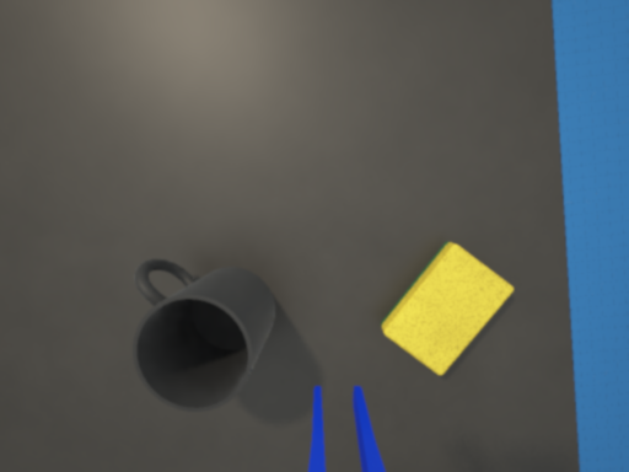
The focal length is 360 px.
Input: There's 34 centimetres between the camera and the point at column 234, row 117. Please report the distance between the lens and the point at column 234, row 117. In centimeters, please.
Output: 34cm
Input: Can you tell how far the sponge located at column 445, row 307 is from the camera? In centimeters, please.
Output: 32.2cm
